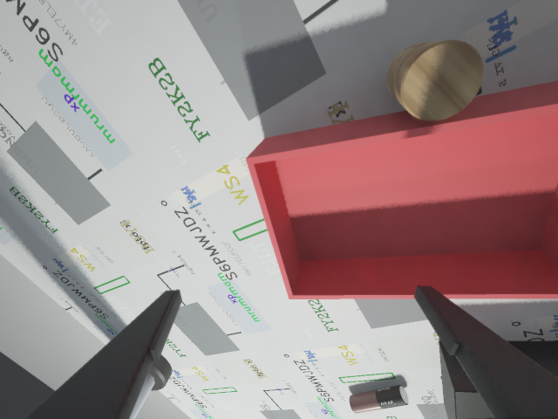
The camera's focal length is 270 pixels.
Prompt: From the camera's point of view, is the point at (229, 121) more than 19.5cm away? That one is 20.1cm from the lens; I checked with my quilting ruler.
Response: yes

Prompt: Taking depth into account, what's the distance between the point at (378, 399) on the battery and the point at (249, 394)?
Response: 19.5cm

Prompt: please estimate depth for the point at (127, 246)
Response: 29.7cm

